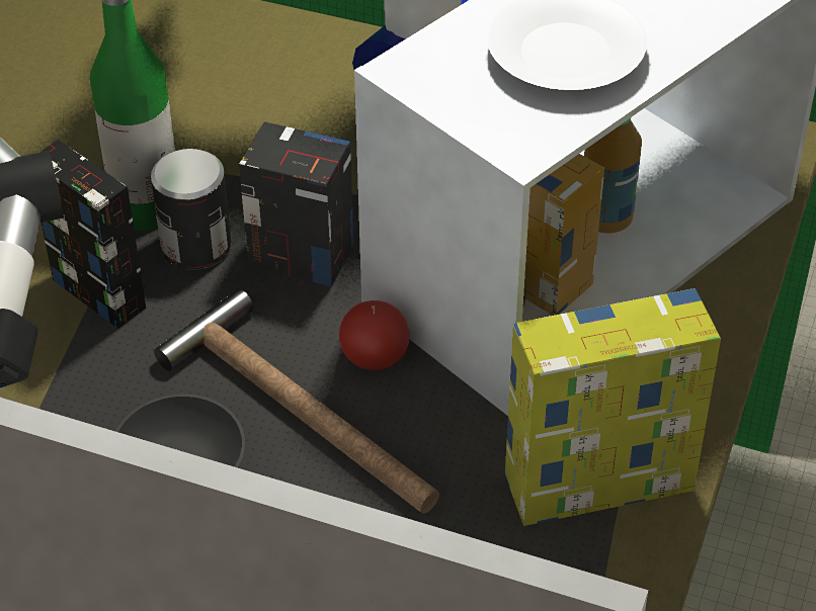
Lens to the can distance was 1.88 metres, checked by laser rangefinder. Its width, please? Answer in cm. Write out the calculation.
Distance = 188.0 cm (your figure)
Endpoints: (156, 214), (227, 204)
Size in pixels = √((227 - 156)² + (214 - 204)²) = 72 px
Focal length ≈ 1850 px
Physical size = distance × size in pixels / focal length = 188.0 × 72 / 1850 = 7.3 cm
